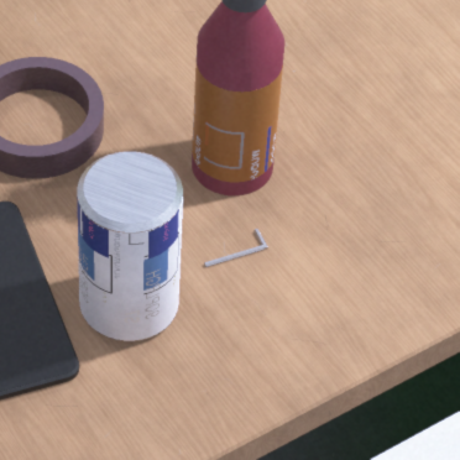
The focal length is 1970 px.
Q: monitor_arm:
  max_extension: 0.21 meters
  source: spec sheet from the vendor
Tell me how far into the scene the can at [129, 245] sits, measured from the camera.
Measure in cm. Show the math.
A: Actual span ≈ 6.4 cm
Edges: (78, 246), (179, 246)
Span in the image = 179 - 78 = 101 px
Distance from the camera = focal length * actual span / span in the image = 1970 * 6.4 / 101 = 124.8 cm
